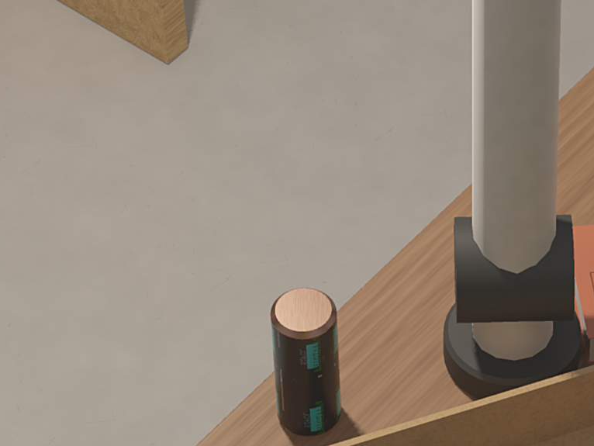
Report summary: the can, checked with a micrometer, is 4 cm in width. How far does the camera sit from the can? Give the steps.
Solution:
True span = 4.0 cm (from the question)
Endpoints: (274, 363), (338, 360)
Apparent span = sqrt((338 - 274)^2 + (363 - 360)^2) = 64 px
Focal length: about 3200 px
Distance from the camera = focal length * true span / apparent span = 3200 * 4.0 / 64 = 200.0 cm
